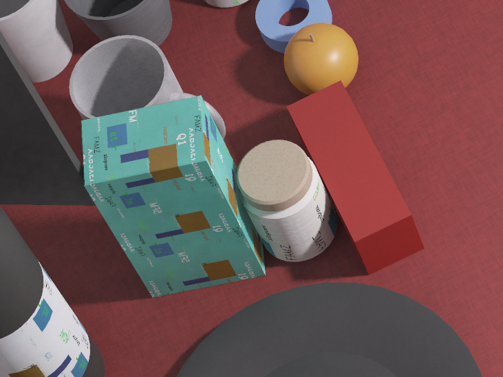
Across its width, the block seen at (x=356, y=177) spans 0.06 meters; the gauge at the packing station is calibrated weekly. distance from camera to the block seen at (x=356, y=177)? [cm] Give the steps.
True size ≈ 6.0 cm (given)
Edge pixels: (327, 191), (383, 163)
Size in pixels = √((383 − 327)² + (191 − 163)²) = 63 px
Focal length ≈ 2310 px
Depth = focal length × true size / size in pixels = 2310 × 6.0 / 63 = 220.0 cm
